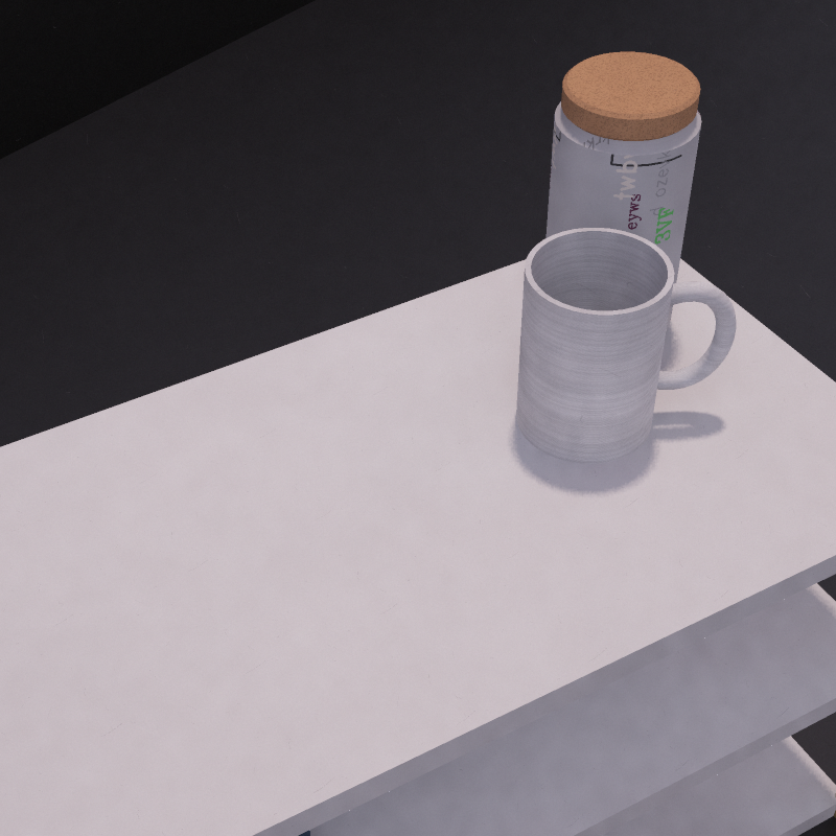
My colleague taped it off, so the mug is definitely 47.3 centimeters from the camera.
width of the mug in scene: 8.4 centimeters
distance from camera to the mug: 47.3 centimeters
